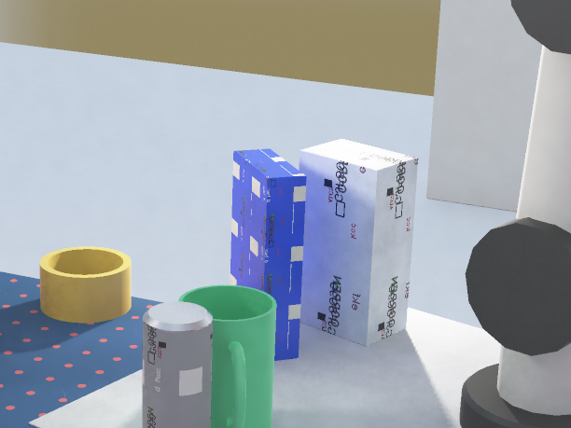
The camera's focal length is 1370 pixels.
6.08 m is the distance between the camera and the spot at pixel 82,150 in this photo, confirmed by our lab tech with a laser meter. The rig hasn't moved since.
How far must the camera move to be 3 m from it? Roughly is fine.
3.08 m
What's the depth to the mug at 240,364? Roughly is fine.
Roughly 1.34 m
